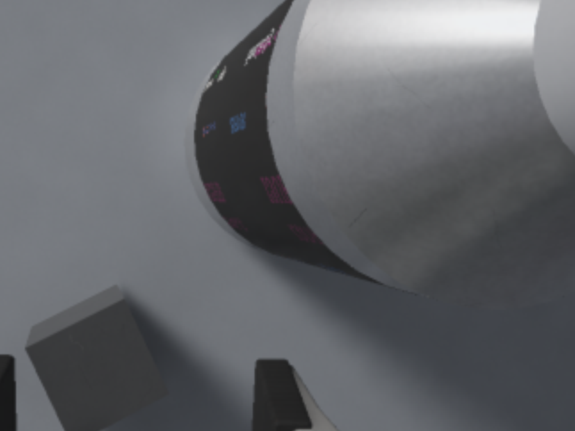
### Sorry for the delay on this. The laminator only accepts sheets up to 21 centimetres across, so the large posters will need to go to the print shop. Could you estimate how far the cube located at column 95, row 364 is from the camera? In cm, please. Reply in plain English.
Roughly 15 centimetres.

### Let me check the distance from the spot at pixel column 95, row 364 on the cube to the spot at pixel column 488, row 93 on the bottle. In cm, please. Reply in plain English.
I'd say 11 centimetres.

